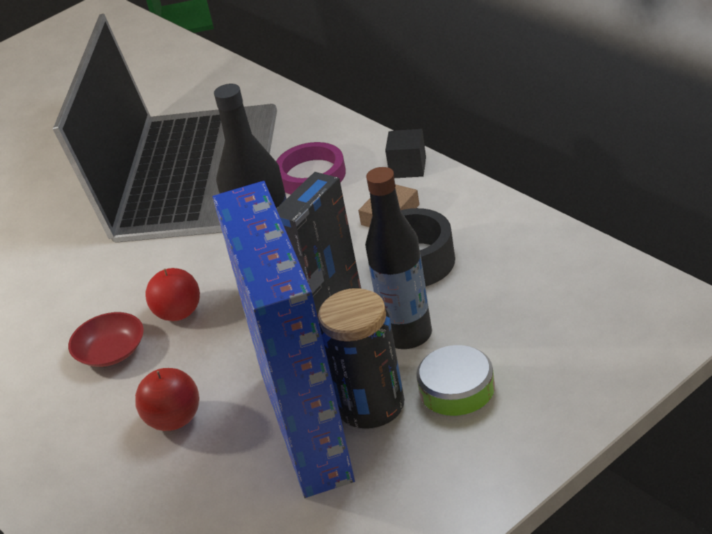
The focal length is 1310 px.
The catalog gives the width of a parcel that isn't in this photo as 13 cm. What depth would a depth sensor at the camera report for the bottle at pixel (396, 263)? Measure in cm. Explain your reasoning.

Real size ≈ 5.8 cm
Opposite edges: (368, 262), (419, 253)
Size in the image = √((419 − 368)² + (262 − 253)²) = 52 px
Distance = focal length × real size / size in the image = 1310 × 5.8 / 52 = 146.1 cm
